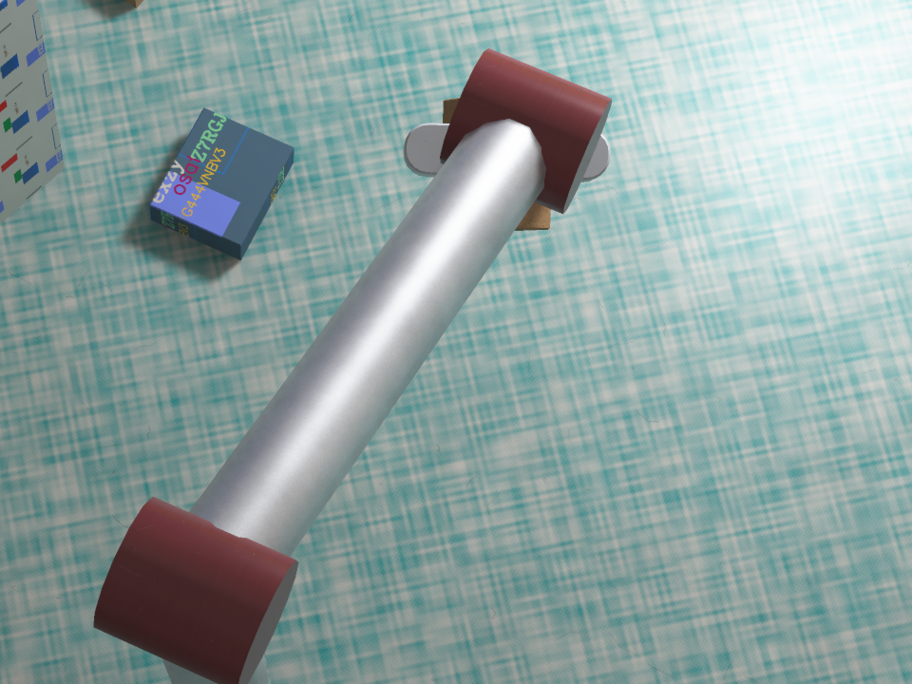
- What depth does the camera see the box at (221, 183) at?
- approx. 1.8 m
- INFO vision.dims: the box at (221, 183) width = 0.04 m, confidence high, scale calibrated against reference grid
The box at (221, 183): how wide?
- 0.04 m
